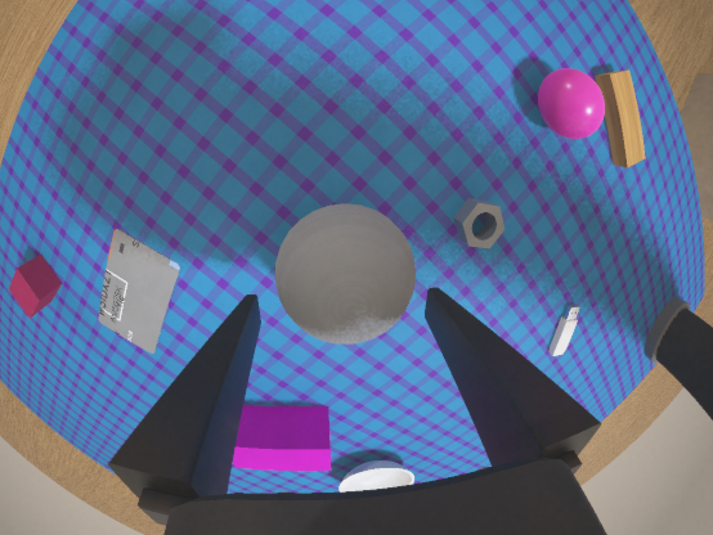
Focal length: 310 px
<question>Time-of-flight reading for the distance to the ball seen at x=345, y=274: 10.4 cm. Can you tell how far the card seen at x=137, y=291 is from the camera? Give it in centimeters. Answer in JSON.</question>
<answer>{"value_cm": 15.7}</answer>
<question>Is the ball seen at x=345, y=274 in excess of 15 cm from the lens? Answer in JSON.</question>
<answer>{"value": false}</answer>
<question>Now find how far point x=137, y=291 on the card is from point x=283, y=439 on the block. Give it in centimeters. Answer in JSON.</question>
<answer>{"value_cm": 13.1}</answer>
